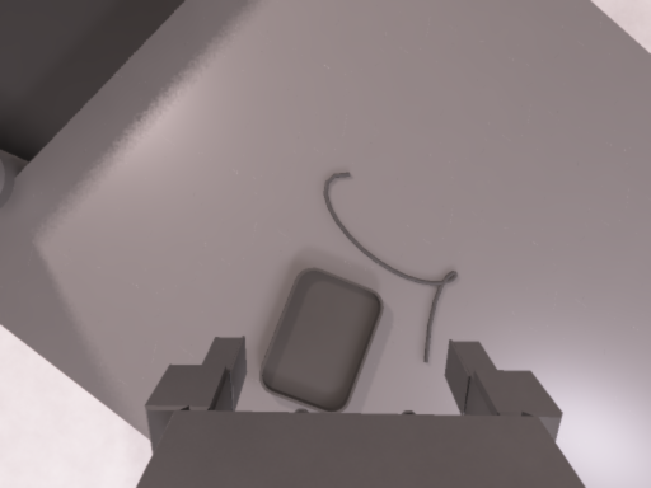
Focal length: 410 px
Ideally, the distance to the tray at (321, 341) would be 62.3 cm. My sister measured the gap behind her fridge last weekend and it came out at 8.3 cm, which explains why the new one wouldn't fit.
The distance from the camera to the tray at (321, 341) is 49.6 cm.
